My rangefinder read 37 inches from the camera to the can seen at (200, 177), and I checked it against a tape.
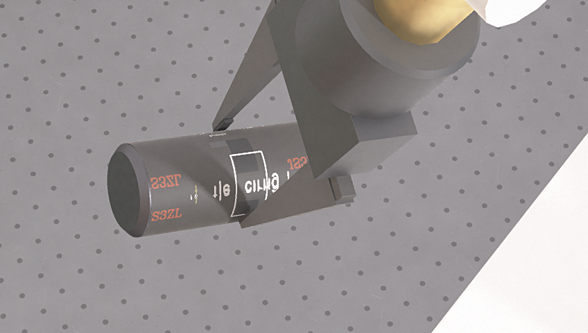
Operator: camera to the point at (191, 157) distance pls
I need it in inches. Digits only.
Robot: 37.1
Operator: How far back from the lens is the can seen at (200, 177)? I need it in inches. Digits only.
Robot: 37
